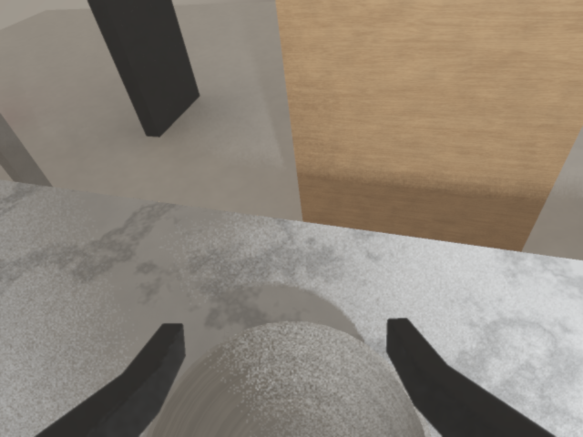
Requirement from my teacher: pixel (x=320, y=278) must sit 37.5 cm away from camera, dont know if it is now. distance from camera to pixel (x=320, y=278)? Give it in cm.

About 32.6 cm.

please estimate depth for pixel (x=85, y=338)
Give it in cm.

Depth: 30.8 cm.

